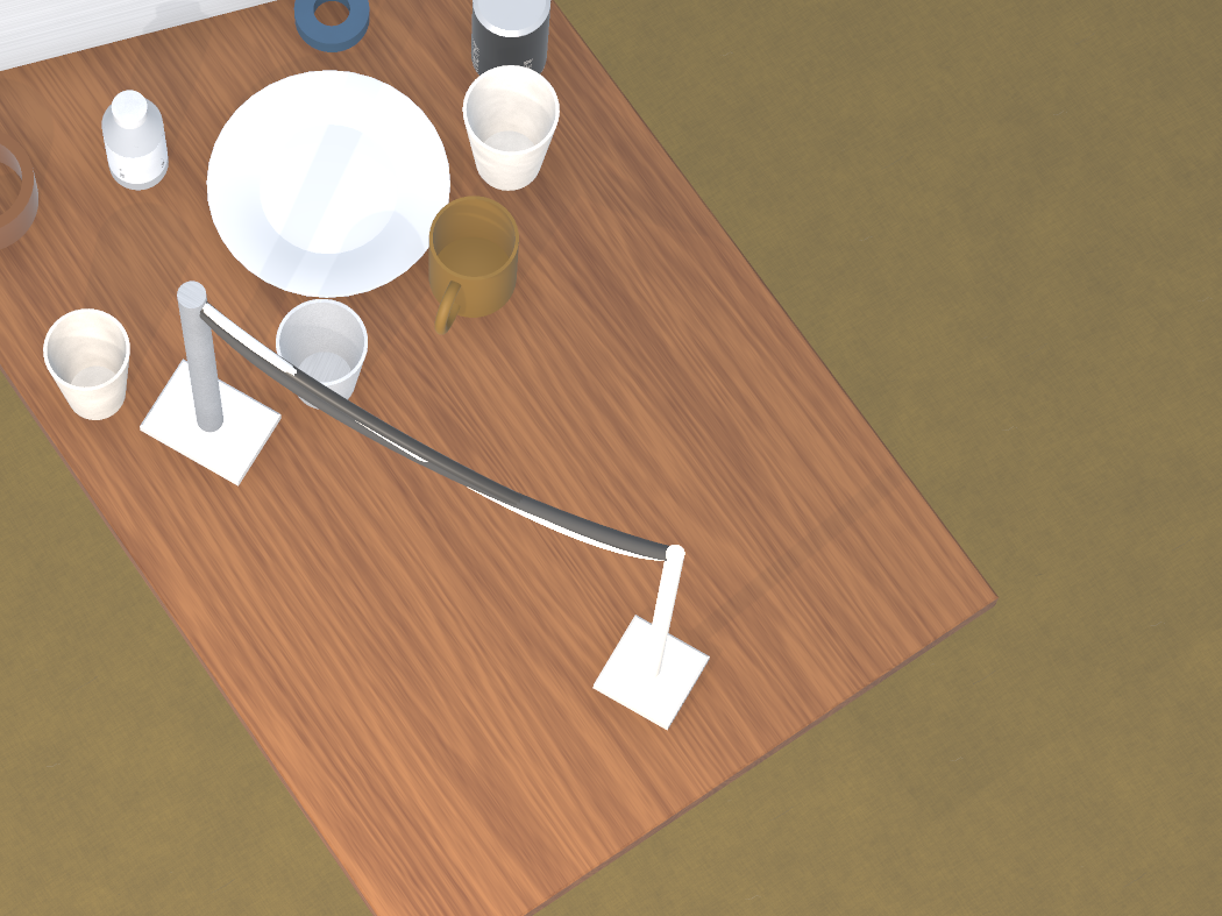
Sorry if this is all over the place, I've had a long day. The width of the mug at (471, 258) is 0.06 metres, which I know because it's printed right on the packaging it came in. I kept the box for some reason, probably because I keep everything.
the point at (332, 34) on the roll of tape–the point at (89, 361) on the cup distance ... 0.3 metres.
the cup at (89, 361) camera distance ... 3.01 metres.
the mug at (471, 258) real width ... 0.06 metres.
